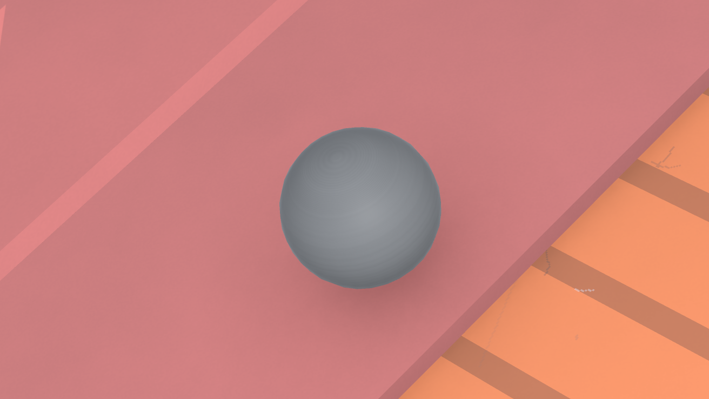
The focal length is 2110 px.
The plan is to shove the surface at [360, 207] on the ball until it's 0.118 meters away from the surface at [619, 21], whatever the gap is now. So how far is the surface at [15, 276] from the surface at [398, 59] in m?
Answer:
approximately 0.132 meters
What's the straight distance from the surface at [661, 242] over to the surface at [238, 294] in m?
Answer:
approximately 0.119 meters
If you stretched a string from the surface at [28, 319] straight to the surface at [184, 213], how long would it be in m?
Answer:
approximately 0.055 meters
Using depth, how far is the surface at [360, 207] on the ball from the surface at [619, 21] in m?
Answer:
approximately 0.115 meters
